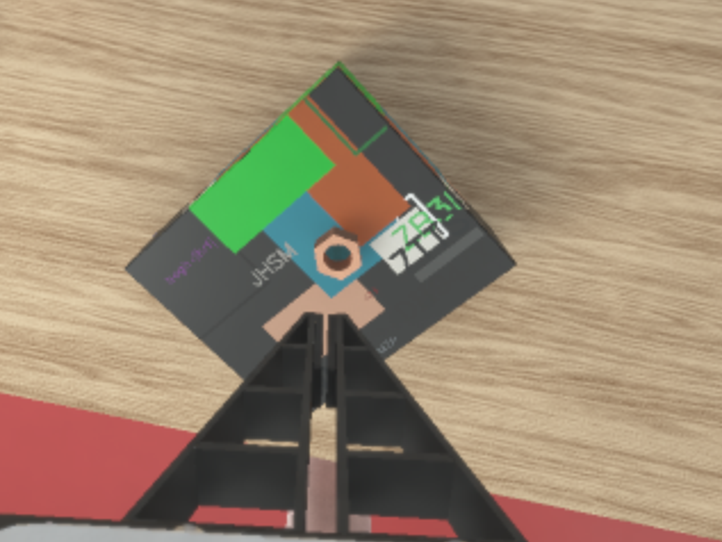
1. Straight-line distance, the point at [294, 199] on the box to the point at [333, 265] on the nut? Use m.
Approximately 0.029 m
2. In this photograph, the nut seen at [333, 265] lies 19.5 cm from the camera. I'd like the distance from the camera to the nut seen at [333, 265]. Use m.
0.195 m
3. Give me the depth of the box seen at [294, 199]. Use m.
Approximately 0.187 m
